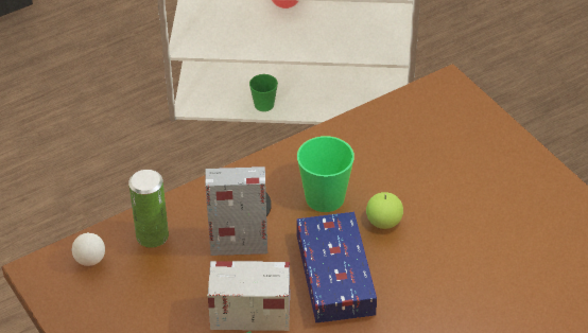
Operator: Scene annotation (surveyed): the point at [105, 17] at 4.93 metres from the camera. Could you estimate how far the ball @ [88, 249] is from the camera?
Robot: 2.67 metres
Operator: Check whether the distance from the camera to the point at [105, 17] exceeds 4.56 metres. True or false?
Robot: true
